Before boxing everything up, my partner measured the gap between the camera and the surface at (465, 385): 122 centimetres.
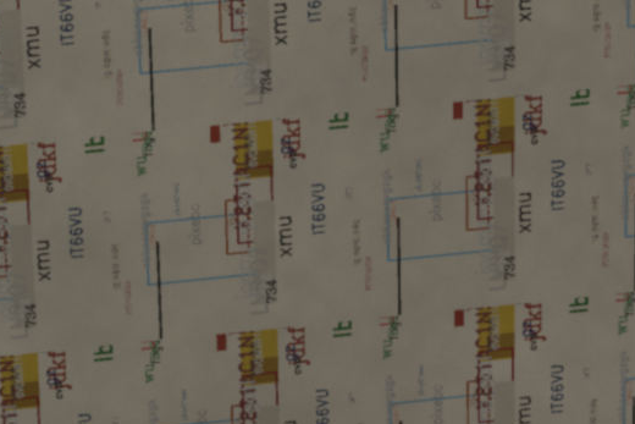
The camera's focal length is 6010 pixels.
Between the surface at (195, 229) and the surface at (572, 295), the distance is 8 centimetres.
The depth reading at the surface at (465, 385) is 122 centimetres.
